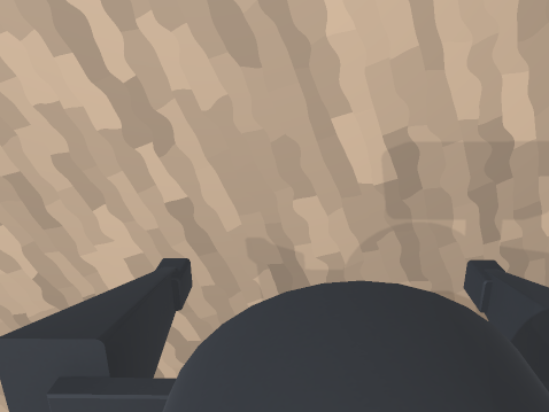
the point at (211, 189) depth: 21 centimetres
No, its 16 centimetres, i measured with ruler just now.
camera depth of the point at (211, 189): 16 centimetres
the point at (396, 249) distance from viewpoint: 16.7 centimetres
